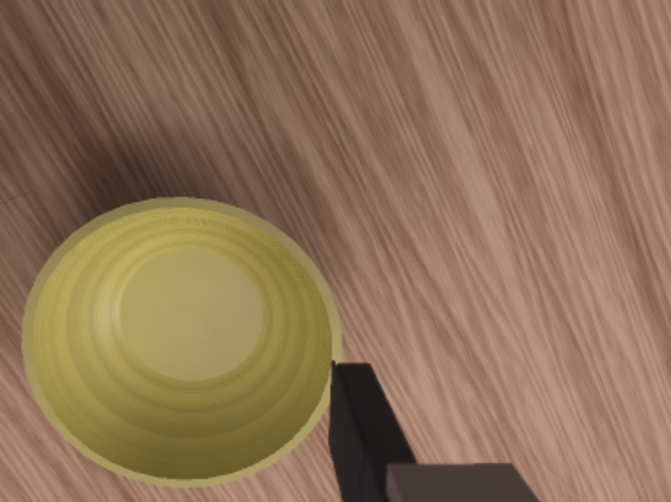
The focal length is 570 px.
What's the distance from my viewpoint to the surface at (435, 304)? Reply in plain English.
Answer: That's 21.1 cm.
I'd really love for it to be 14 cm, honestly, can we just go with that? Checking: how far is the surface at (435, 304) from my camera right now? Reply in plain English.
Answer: About 21.1 cm.
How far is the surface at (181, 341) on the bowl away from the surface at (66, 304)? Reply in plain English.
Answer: Looks like 4.2 cm.
